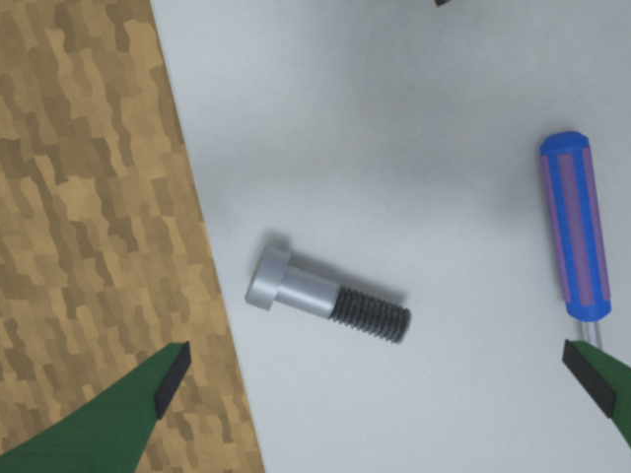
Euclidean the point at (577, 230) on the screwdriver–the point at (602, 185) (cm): 2.8
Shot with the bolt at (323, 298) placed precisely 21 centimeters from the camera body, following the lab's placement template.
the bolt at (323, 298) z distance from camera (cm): 21
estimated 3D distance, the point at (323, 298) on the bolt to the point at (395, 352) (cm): 5.6
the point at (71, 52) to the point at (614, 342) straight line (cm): 100.6
